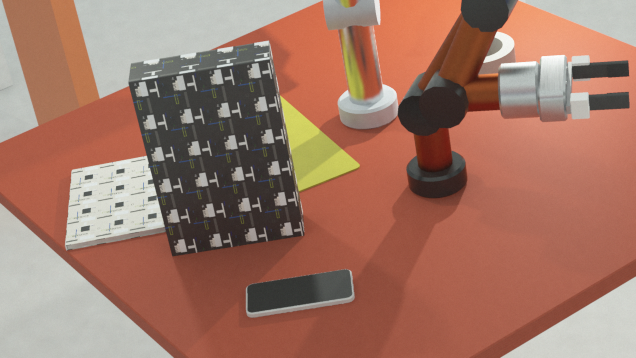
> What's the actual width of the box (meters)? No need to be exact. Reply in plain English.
I'd put it at 0.2 m.
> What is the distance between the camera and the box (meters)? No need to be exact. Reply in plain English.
Depth: 2.1 m.
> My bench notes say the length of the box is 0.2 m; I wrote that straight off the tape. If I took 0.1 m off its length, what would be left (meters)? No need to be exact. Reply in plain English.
That comes to 0.1 m.
